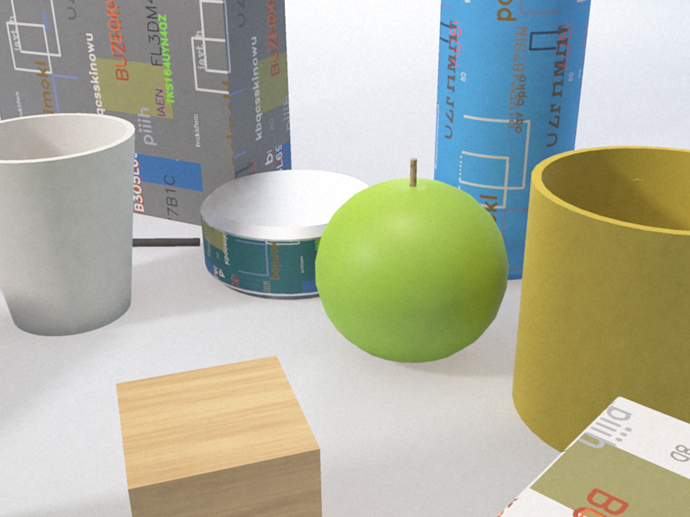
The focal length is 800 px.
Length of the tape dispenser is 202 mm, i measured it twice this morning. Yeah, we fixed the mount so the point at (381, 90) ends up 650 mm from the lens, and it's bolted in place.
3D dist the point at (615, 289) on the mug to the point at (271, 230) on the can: 142 mm
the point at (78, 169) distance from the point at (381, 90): 416 mm
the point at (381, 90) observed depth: 650 mm
